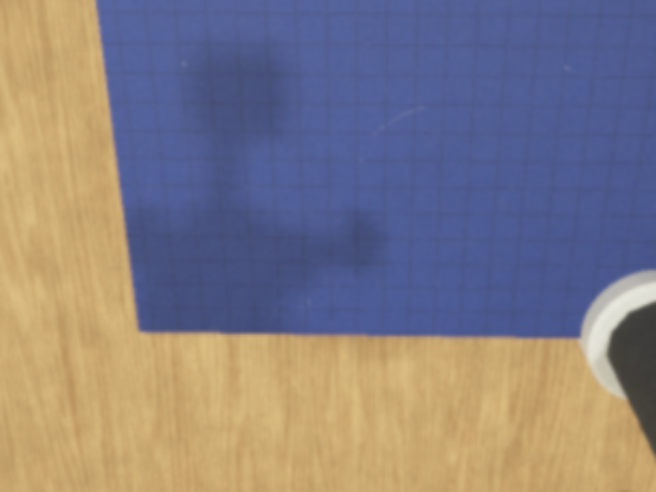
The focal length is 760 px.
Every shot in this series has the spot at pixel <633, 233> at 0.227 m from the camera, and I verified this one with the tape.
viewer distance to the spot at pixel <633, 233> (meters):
0.227
